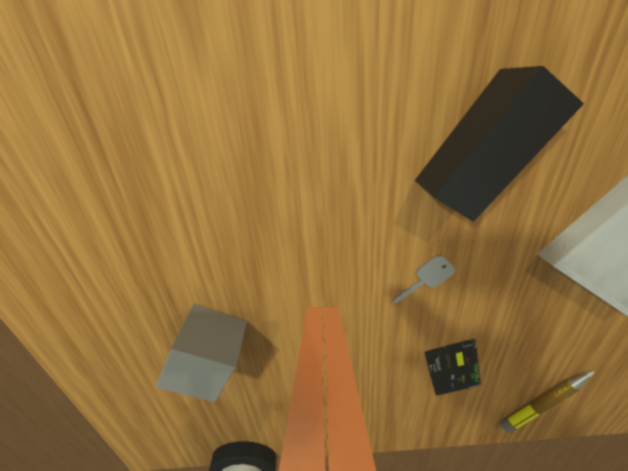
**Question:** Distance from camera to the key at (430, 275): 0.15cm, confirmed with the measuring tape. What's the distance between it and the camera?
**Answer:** 0.15cm can't be right. It looks like about 24.3cm.

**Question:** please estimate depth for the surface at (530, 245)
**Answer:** 23.5cm.

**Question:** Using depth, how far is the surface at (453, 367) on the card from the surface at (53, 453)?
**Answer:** 253.4cm.

